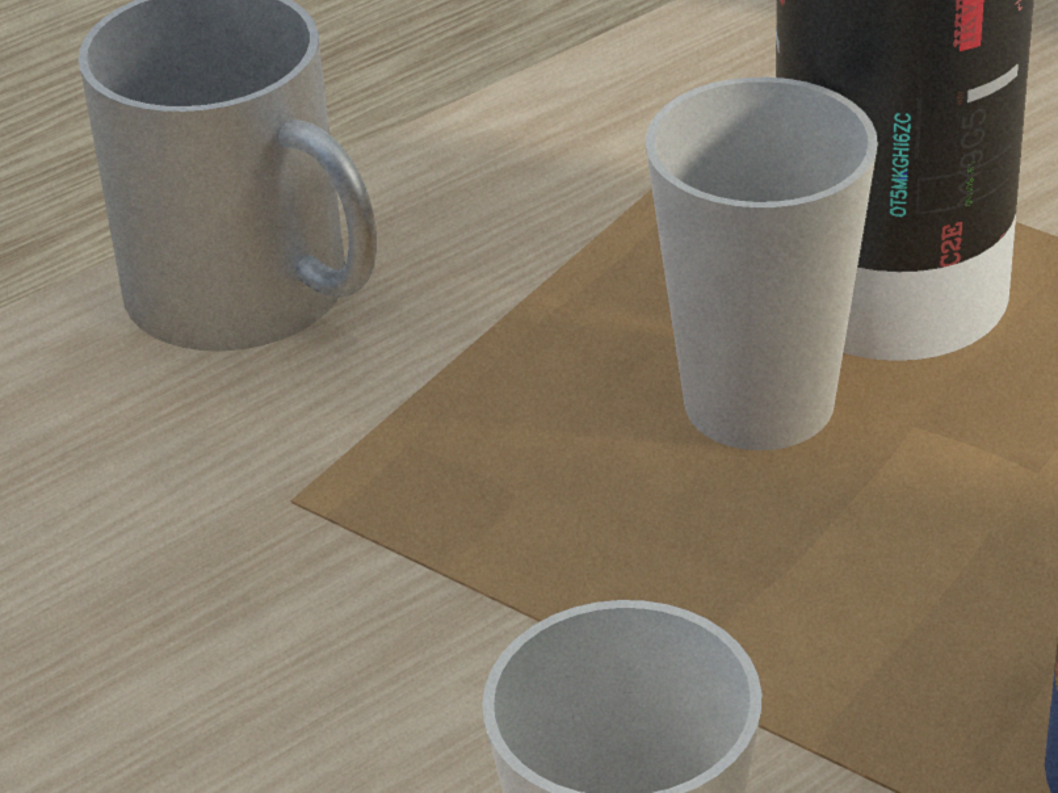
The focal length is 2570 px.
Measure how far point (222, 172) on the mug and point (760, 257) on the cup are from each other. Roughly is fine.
0.2 metres
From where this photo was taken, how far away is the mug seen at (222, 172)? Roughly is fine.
0.89 metres
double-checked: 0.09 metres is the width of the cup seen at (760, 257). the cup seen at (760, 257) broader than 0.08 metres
yes
